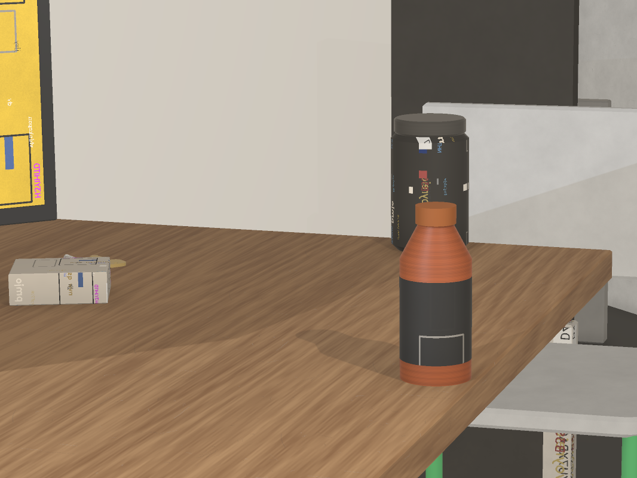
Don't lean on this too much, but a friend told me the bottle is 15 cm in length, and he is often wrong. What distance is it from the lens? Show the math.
Physical size ≈ 13.3 cm
Edge pixels: (435, 201), (435, 386)
Apparent size = 386 − 201 = 185 px
Focal length ≈ 1940 px
Distance from the camera = focal length × physical size ÷ apparent size = 1940 × 13.3 ÷ 185 = 139.5 cm
